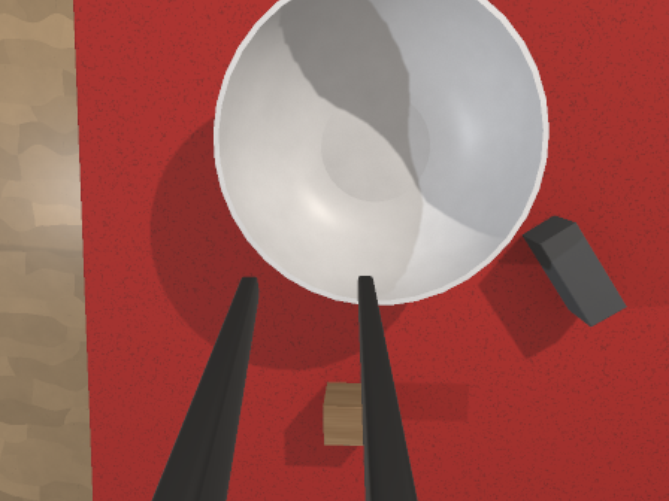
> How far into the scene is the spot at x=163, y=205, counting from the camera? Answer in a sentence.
It's about 33.1 cm away.
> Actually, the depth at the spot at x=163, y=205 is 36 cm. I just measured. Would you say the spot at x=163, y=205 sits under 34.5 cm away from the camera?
no
